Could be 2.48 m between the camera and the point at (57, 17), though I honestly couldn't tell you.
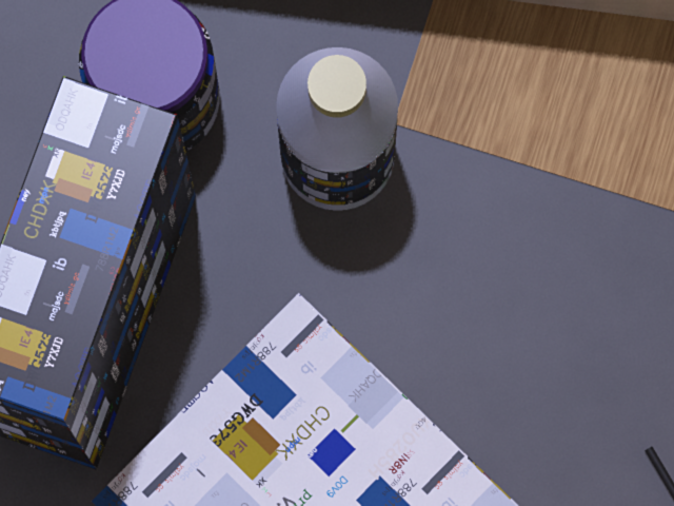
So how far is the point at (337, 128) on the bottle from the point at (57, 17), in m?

0.24

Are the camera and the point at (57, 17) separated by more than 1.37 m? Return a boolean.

True

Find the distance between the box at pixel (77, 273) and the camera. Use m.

1.59

